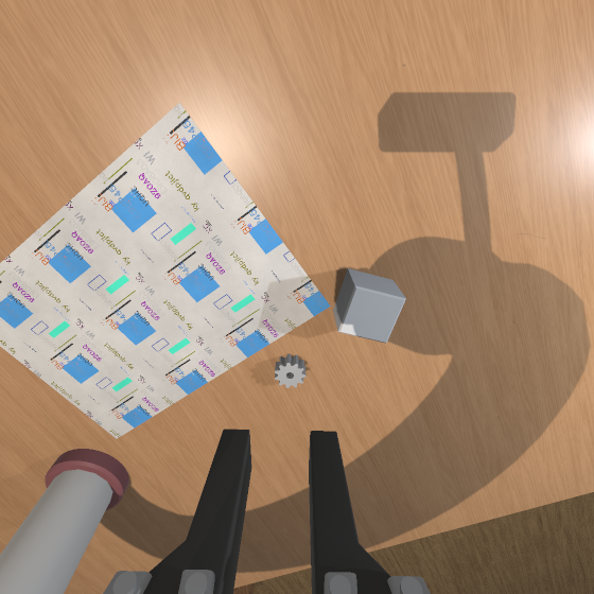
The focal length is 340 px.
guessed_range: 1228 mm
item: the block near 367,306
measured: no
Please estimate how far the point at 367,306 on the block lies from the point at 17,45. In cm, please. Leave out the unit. 32
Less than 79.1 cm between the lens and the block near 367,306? Yes.
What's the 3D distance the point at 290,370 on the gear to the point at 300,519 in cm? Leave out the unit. 25.6
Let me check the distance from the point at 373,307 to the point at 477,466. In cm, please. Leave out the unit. 29.2
